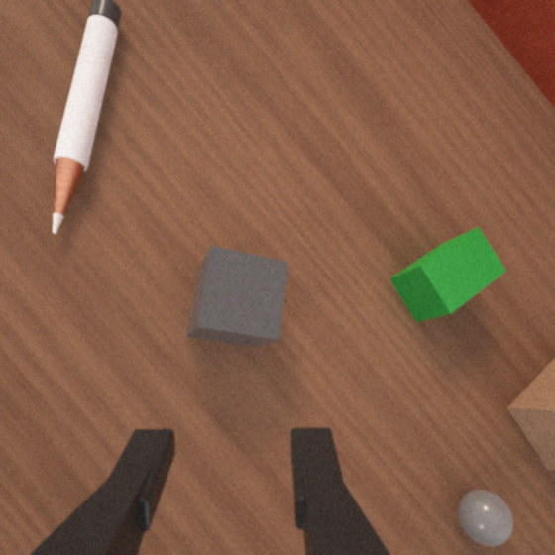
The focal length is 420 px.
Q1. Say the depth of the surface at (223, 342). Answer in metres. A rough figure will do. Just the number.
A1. 0.23

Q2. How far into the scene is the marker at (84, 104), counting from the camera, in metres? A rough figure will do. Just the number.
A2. 0.22

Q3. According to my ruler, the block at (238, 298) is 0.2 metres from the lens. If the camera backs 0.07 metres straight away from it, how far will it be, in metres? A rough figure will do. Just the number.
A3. 0.27

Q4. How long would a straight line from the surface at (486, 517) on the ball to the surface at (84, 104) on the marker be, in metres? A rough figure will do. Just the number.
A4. 0.31

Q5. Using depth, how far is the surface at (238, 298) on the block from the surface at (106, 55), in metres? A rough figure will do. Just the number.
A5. 0.16

